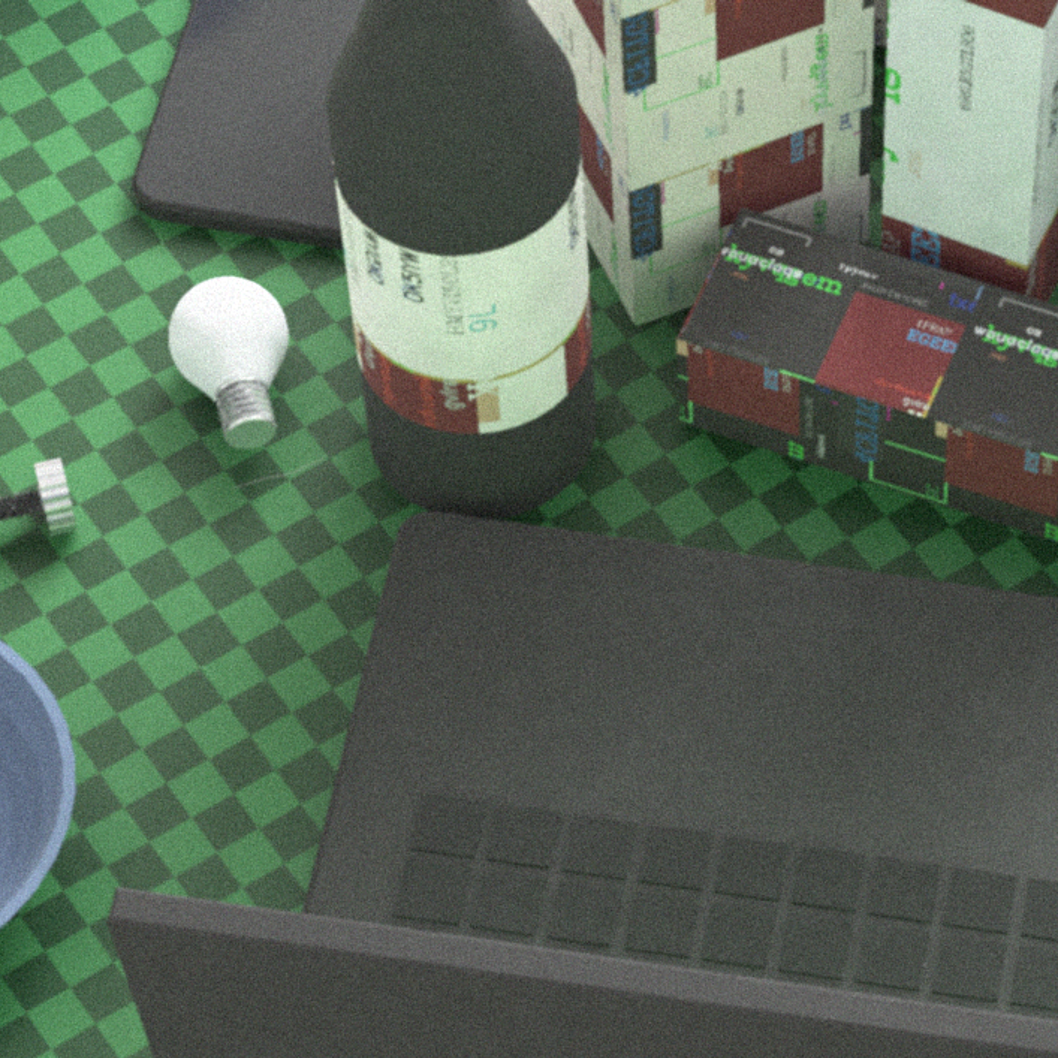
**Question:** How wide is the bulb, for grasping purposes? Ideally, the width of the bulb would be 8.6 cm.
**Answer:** I'd say 2.7 cm.

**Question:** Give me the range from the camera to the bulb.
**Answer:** Roughly 125.1 cm.

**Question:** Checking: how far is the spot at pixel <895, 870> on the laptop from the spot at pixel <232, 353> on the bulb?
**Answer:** Around 22.5 cm, point to point.

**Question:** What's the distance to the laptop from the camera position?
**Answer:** 119.1 cm from the camera.

